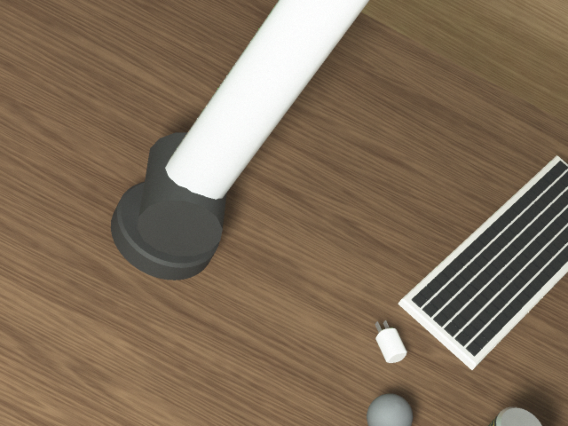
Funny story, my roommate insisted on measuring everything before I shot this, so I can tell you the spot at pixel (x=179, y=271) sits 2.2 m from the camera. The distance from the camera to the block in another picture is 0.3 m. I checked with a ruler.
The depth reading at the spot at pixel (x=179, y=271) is 2.2 m.
